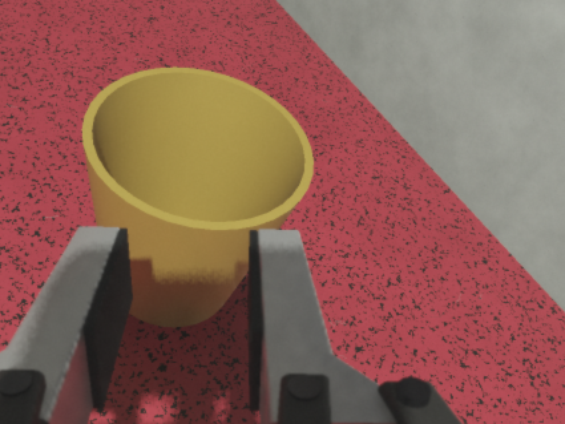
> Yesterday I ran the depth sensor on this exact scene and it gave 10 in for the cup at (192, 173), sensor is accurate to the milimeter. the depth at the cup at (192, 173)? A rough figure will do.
10 in.
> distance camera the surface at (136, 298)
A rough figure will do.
The depth is 9 in.
